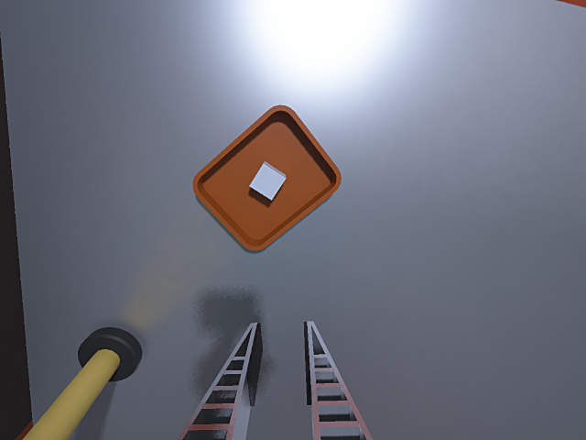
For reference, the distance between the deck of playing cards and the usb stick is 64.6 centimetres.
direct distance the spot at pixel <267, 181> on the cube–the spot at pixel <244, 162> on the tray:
5 centimetres.
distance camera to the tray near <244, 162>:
38.4 centimetres.
